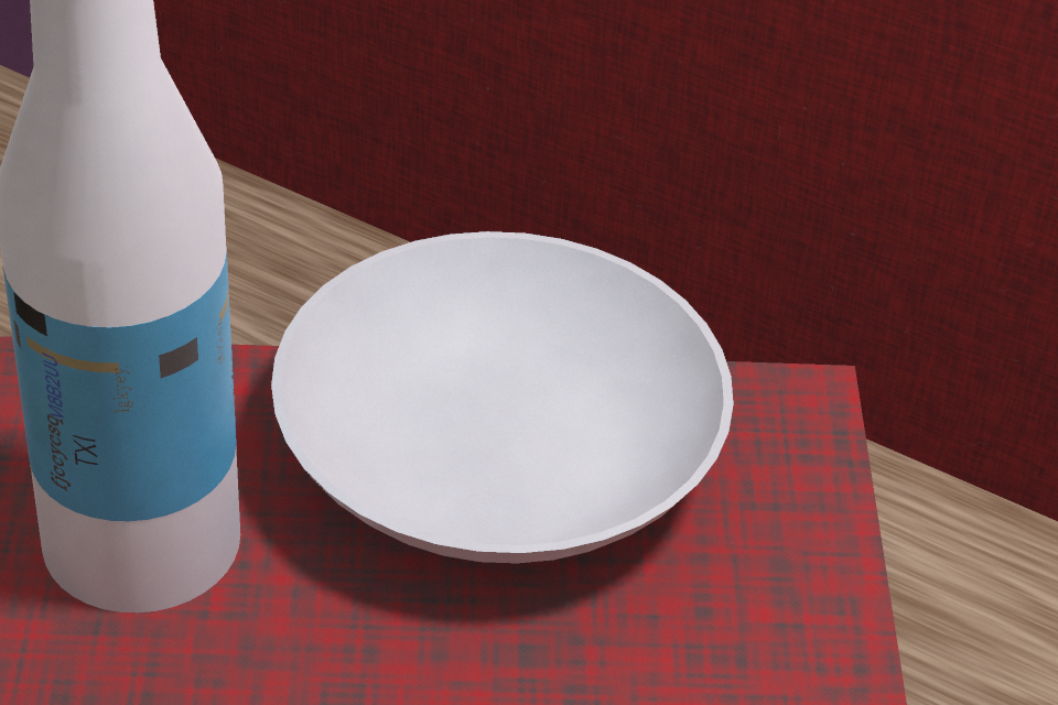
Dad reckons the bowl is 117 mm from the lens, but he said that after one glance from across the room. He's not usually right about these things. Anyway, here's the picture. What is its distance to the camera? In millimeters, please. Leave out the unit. 759
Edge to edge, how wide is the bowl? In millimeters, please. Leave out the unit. 141
